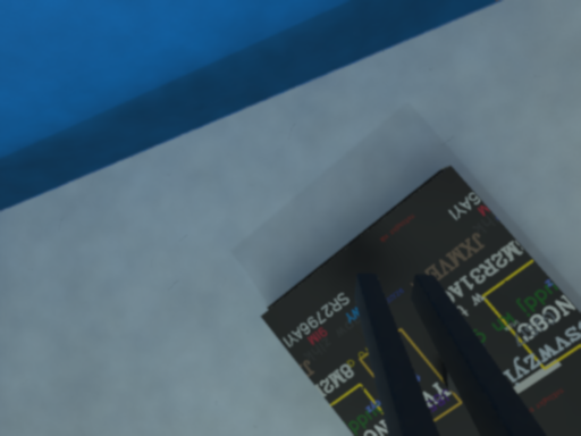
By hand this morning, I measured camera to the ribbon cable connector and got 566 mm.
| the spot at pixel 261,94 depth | 349 mm |
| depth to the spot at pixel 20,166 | 319 mm |
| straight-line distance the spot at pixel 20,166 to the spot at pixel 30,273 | 125 mm |
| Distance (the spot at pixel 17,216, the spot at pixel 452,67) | 357 mm |
